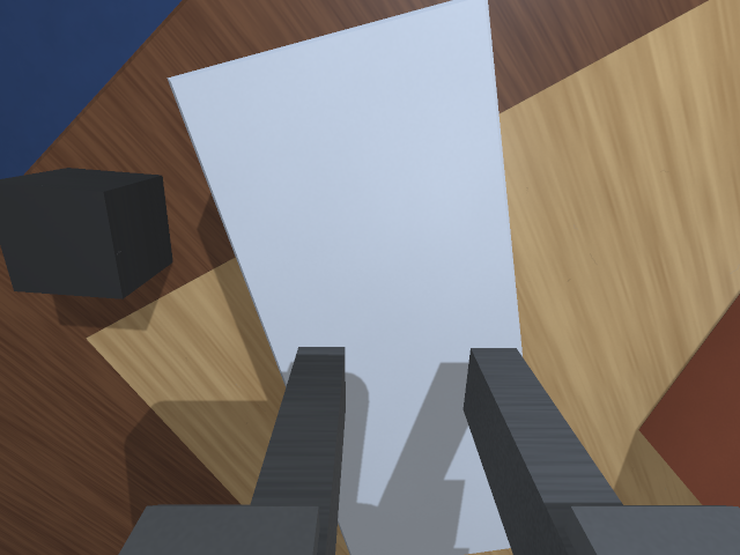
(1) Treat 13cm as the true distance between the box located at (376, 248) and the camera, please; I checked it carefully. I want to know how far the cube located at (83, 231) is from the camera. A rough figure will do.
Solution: 16cm
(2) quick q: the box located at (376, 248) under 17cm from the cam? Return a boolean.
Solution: true
